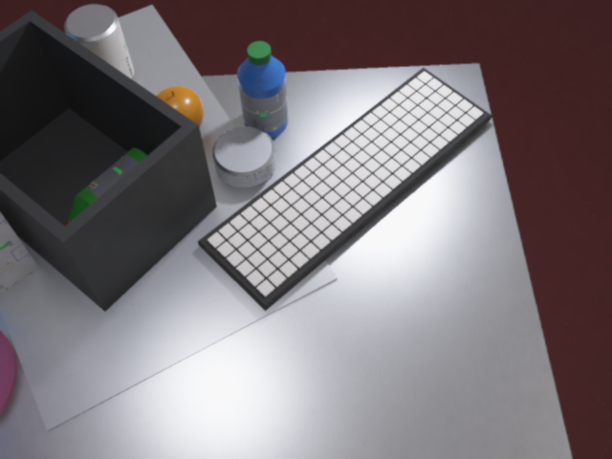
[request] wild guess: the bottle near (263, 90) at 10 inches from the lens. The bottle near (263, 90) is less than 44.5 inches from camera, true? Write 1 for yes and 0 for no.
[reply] 1
